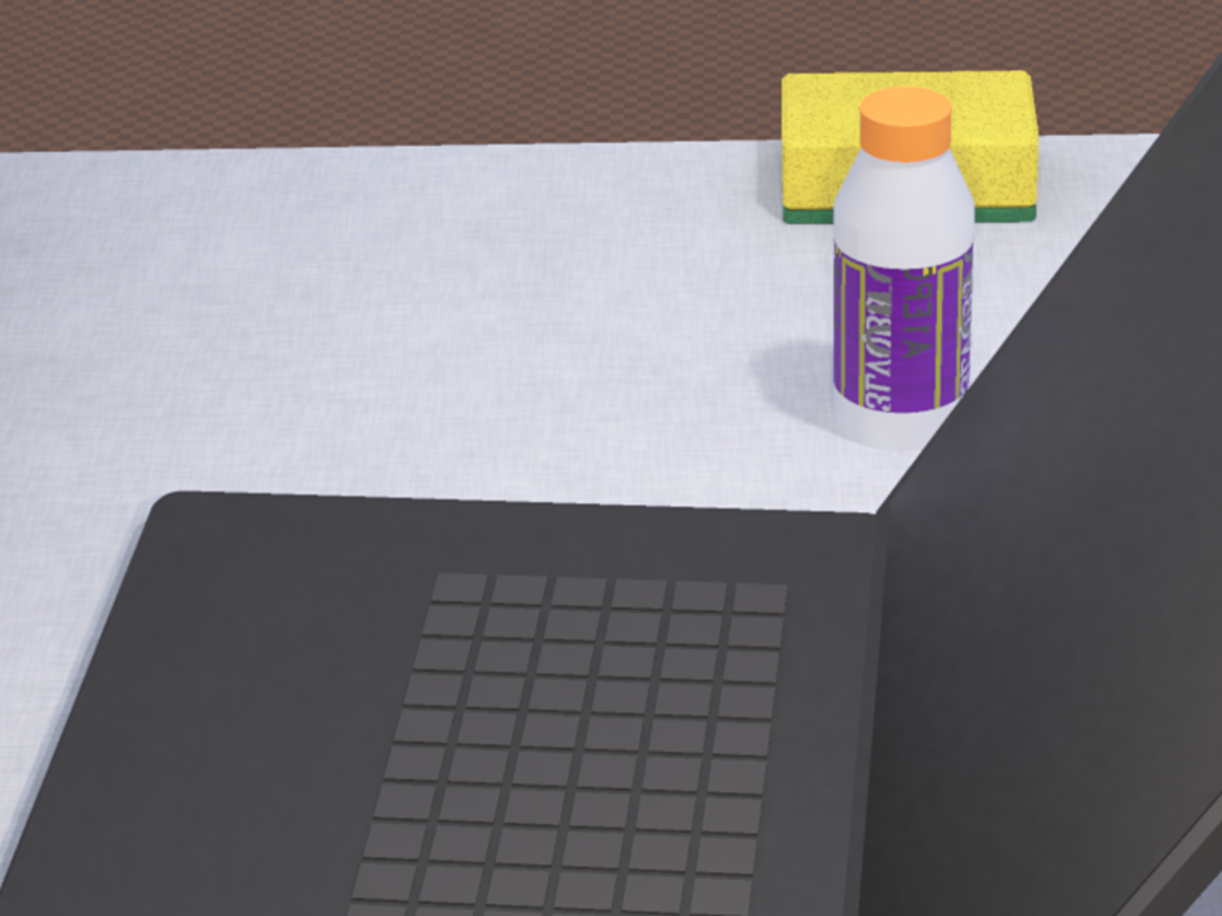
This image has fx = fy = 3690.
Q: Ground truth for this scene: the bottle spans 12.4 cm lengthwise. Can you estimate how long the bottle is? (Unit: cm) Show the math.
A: Actual span ≈ 12.4 cm (from the question)
Answer: 12.4 cm
